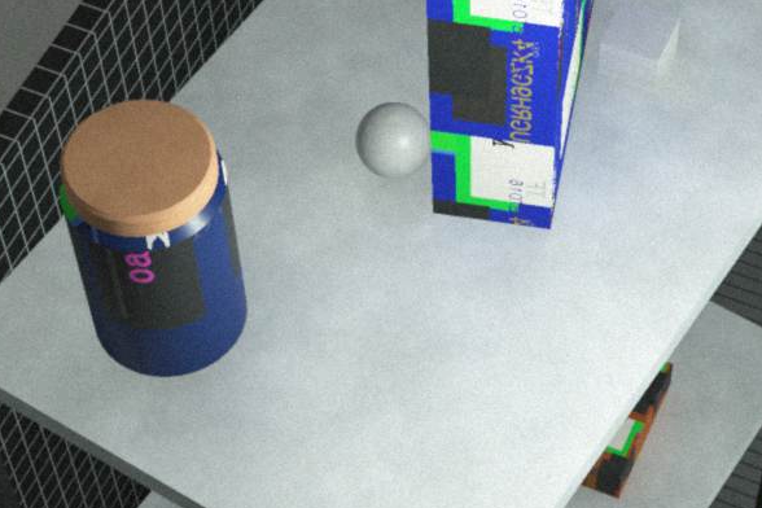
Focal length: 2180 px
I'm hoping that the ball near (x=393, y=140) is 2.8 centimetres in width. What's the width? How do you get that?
Distance from the camera ~ 111.3 cm
Edges: (355, 140), (429, 140)
Size in pixels = 429 - 355 = 74 px
Actual size = distance from the camera * size in pixels / focal length = 111.3 * 74 / 2180 = 3.8 cm
